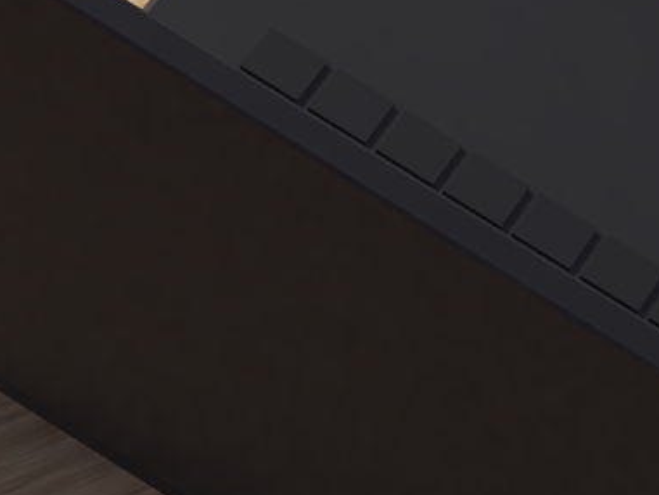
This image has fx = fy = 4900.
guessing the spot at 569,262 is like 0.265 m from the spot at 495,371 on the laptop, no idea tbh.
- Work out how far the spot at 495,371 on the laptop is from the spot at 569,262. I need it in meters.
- 0.218 m
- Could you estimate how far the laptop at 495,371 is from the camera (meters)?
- 0.94 m
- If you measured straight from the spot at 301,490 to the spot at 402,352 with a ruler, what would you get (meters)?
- 0.098 m
